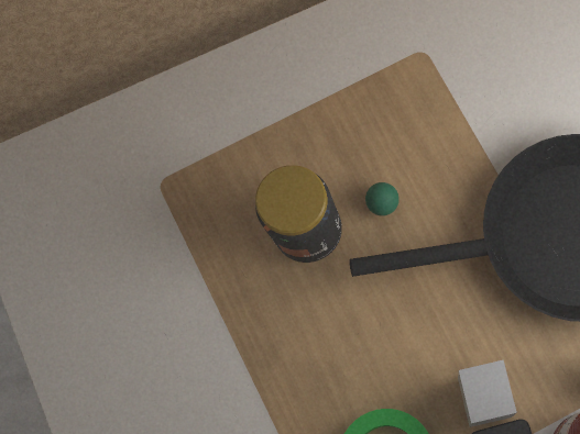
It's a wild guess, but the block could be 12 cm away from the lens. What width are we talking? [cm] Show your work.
Distance ≈ 104.3 cm
Edge pixels: (463, 398), (509, 387)
Apparent size = √((509 - 463)² + (398 - 387)²) = 47 px
Focal length ≈ 920 px
True size = distance · apparent size / focal length = 104.3 · 47 / 920 = 5.3 cm
